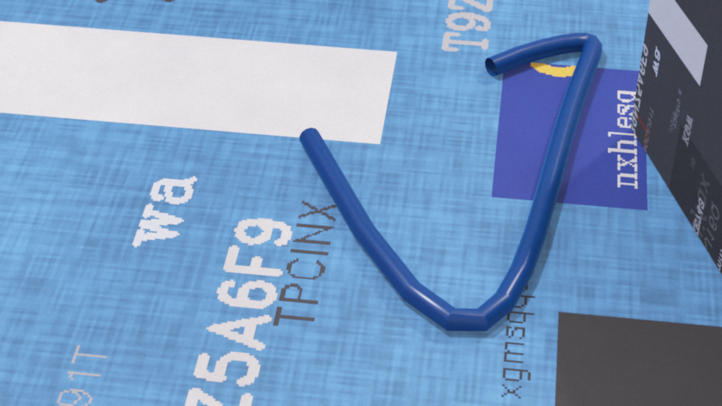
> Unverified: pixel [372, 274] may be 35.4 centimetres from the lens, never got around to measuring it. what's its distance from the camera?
roughly 40.7 centimetres
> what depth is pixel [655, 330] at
roughly 39.2 centimetres
